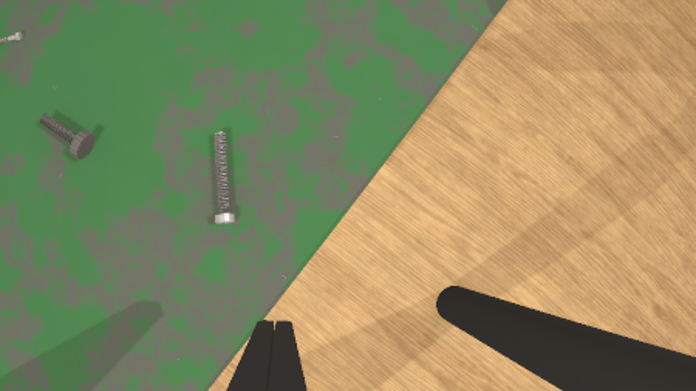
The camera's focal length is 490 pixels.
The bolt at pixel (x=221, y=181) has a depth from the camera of 222 mm.
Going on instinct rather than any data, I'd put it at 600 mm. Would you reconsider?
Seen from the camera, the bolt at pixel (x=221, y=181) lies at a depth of 222 mm.
